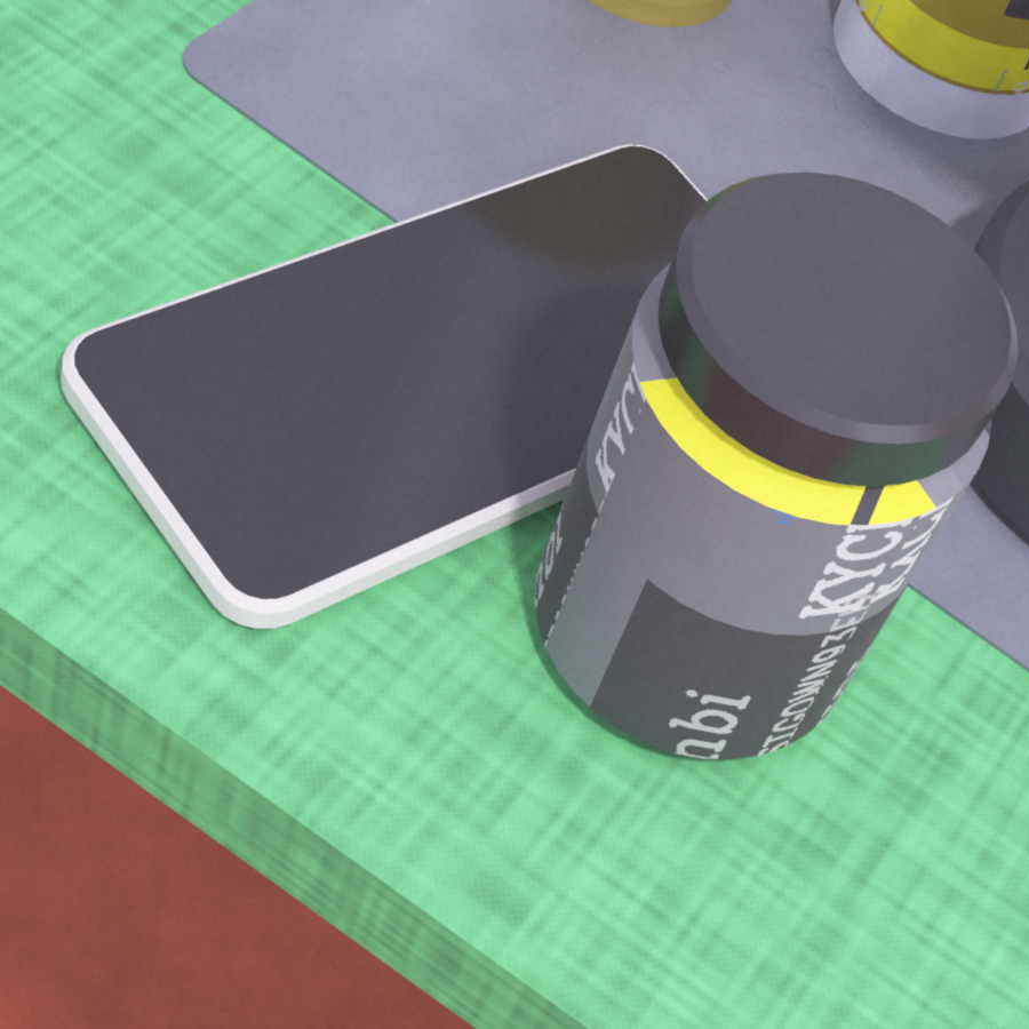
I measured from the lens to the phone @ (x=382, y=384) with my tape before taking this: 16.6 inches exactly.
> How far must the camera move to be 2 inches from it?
14.6 inches
